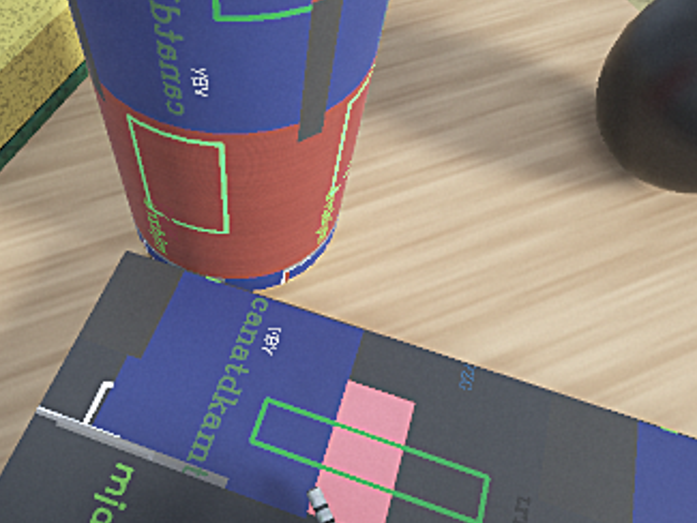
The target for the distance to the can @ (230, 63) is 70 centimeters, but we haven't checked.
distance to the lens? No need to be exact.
10 centimeters.
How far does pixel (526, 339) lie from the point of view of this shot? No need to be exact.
18 centimeters.
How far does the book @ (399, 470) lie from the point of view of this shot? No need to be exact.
14 centimeters.
